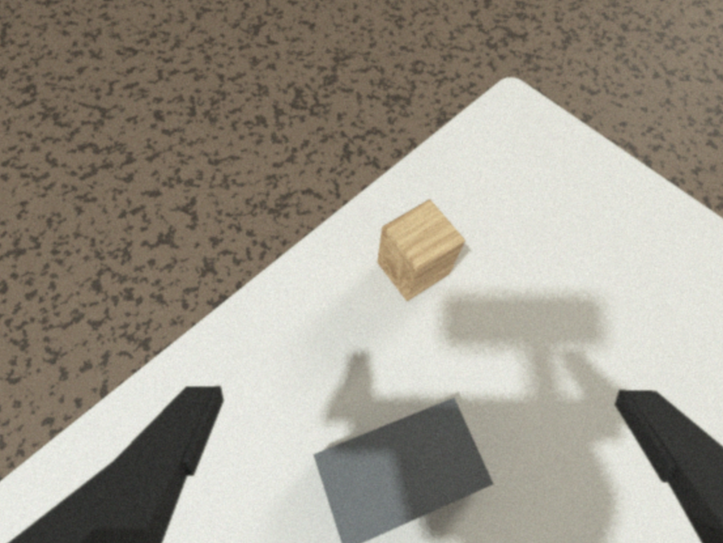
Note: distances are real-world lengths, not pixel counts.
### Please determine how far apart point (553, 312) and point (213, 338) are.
7.7 in

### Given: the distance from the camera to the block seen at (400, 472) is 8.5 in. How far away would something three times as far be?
25.5 in

